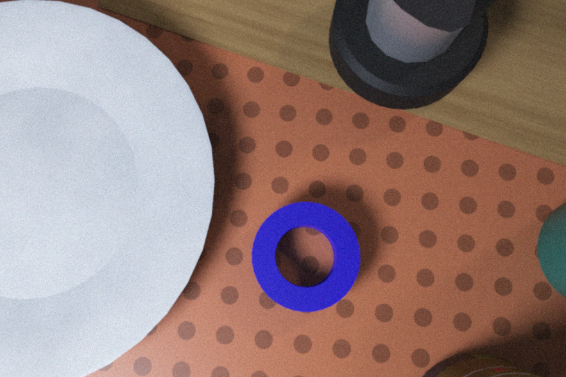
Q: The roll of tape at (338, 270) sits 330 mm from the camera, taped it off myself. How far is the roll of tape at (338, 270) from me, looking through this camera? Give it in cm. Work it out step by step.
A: Distance = 33.0 cm, as given
No estimate is needed, so the answer is 33.0 cm.
